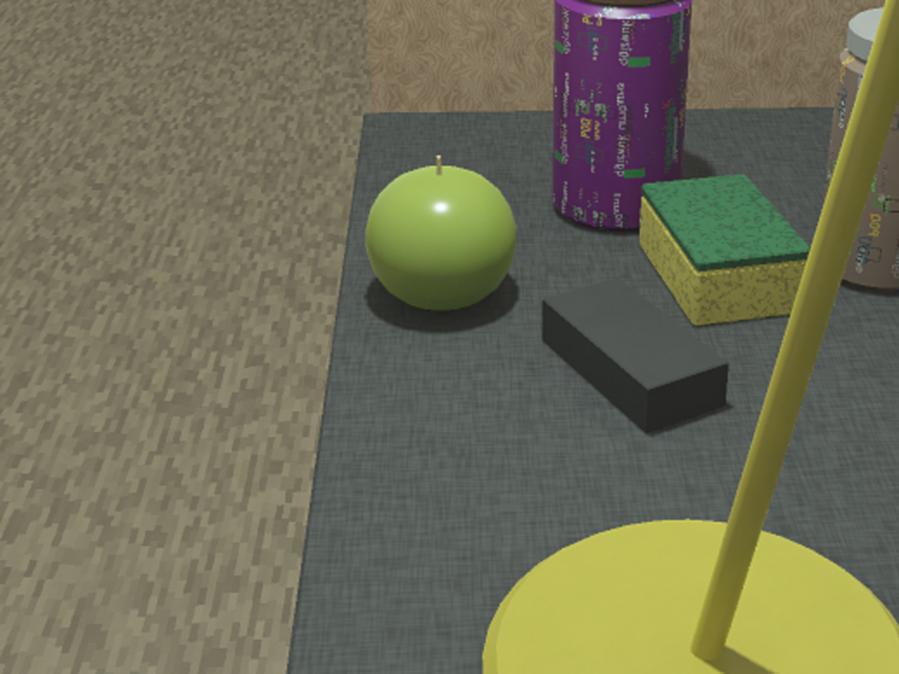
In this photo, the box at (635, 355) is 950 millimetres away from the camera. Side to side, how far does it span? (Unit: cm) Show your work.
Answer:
Depth: about 95.0 cm (from the question)
Opposite edges: (600, 392), (667, 314)
Span in the image = sqrt((667 - 600)^2 + (392 - 314)^2) = 103 px
Focal length: about 1400 px
Real span = depth * span in the image / focal length = 95.0 * 103 / 1400 = 7.0 cm
